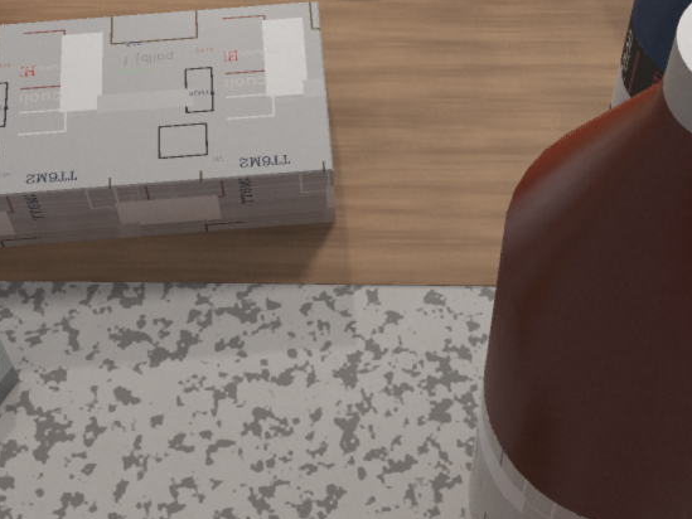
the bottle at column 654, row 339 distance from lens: 31.9 cm
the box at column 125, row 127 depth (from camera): 61.1 cm
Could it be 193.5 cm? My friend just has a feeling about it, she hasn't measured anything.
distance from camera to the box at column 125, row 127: 61.1 cm
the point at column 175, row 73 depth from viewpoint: 62.6 cm
